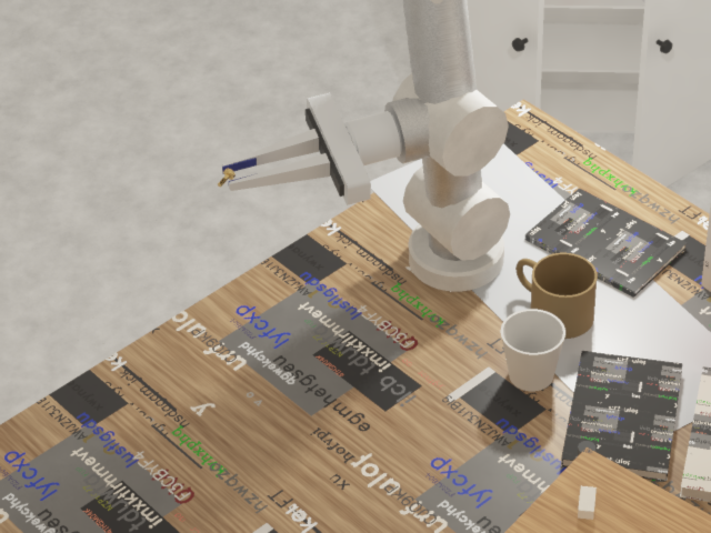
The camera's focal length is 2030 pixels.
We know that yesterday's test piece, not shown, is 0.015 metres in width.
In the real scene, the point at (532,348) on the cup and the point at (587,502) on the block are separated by 0.45 metres, point to point.
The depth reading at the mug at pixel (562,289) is 2.71 metres.
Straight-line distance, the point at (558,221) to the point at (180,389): 0.59 metres.
